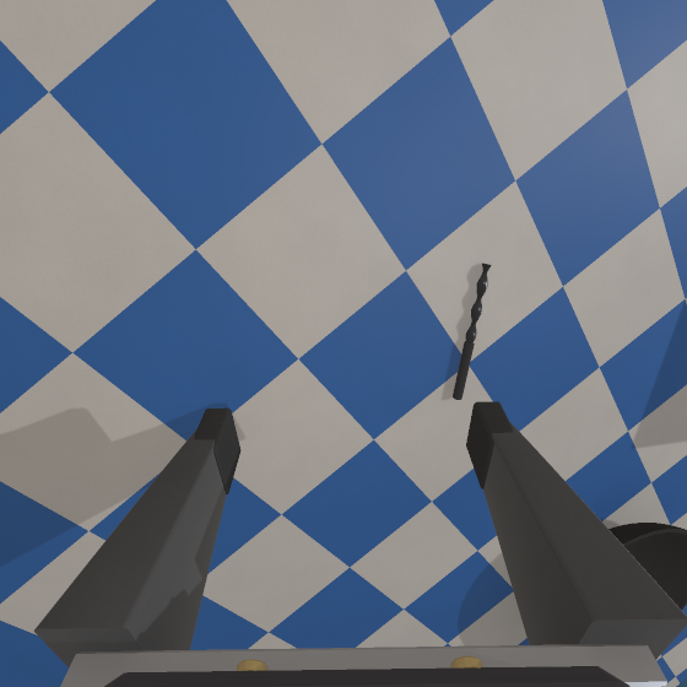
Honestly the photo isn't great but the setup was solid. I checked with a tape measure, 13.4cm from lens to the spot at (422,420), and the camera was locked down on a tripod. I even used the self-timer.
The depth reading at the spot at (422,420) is 13.4cm.
